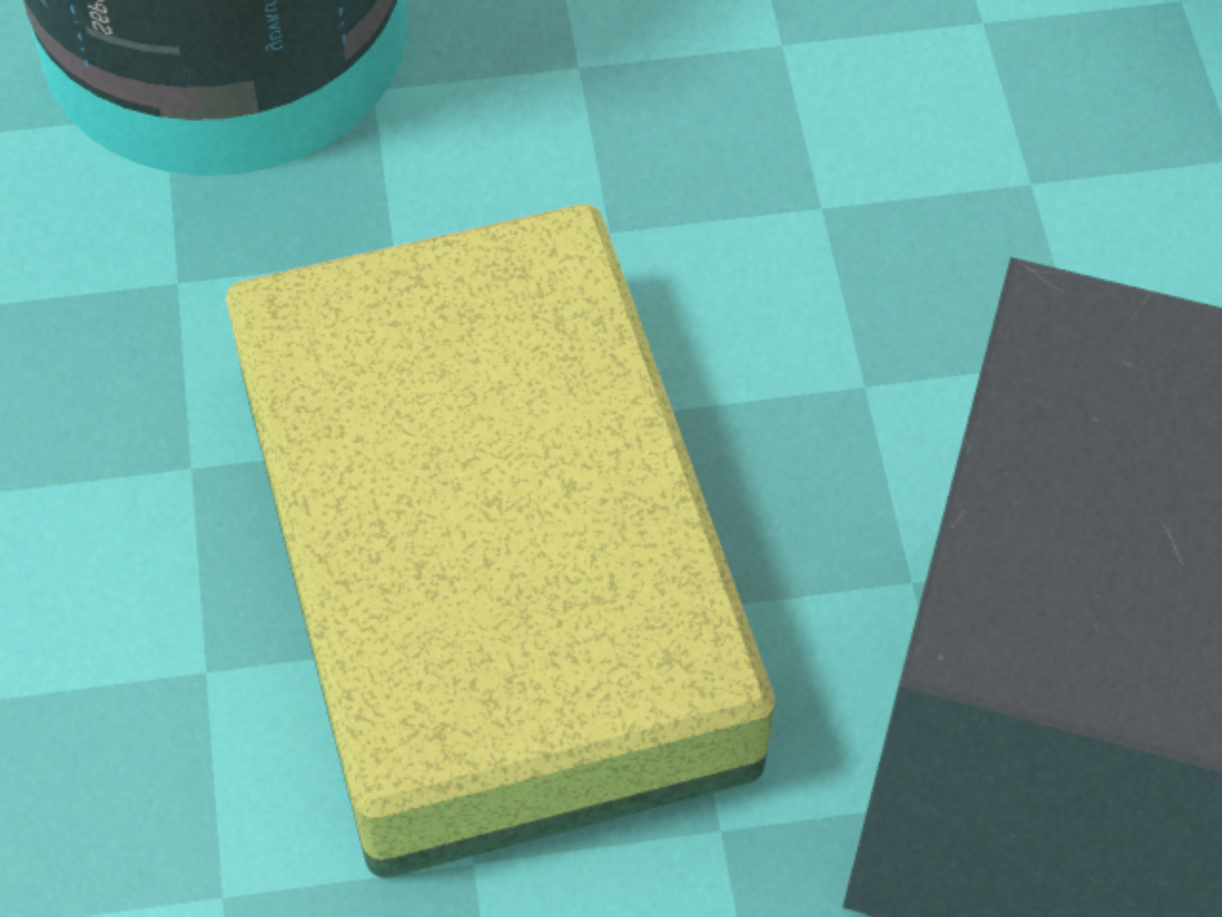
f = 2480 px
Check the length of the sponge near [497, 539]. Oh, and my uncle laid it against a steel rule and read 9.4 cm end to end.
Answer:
9.4 cm
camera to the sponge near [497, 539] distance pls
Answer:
approximately 35.8 cm
